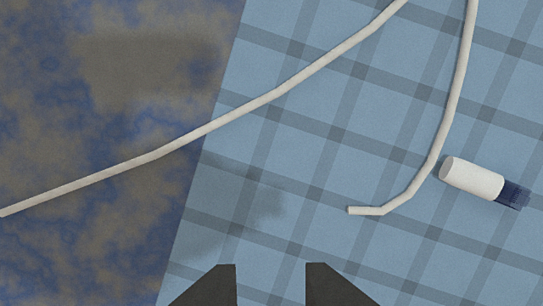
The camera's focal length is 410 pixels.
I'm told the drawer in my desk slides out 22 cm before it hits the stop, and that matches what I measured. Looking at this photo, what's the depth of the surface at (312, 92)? 20.5 cm
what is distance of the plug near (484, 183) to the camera 19.9 cm
